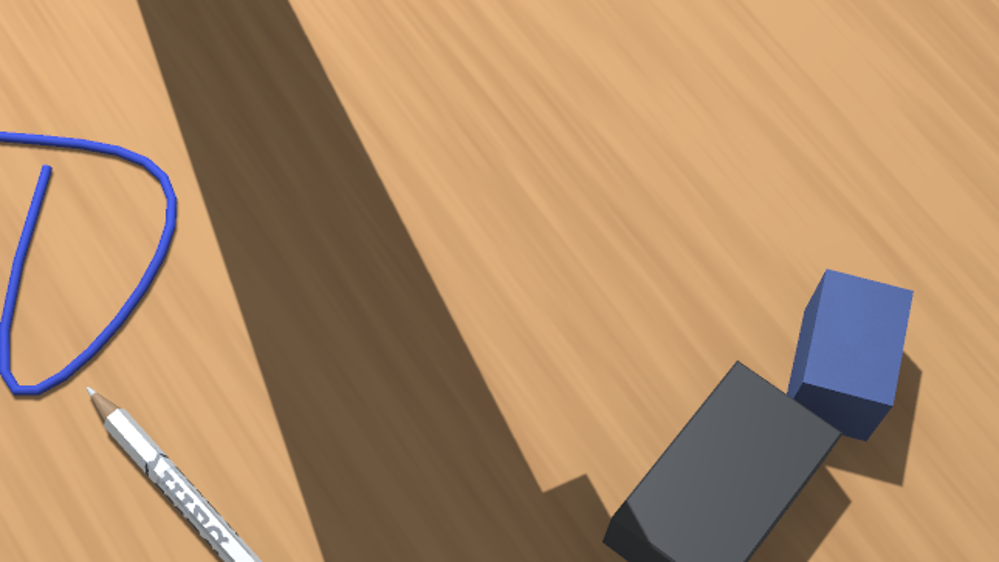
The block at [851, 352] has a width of 0.032 m.
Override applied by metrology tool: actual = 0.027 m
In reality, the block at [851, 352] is 0.027 m wide.
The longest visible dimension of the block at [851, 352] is 0.042 m.
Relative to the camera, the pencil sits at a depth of 0.412 m.
